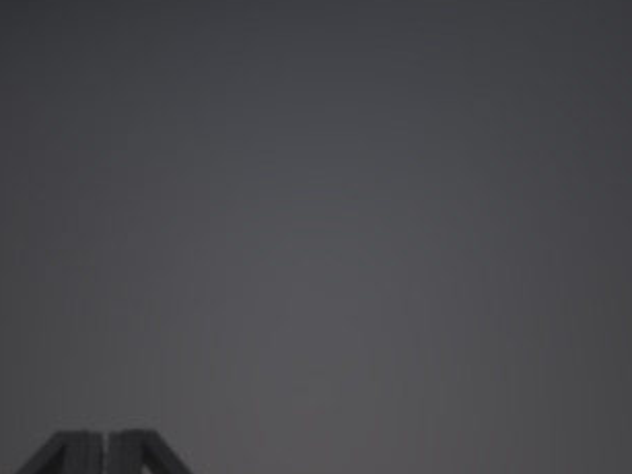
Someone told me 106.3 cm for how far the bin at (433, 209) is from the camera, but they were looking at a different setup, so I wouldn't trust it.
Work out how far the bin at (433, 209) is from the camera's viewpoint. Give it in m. 0.246
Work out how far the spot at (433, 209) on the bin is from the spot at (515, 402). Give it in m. 0.053
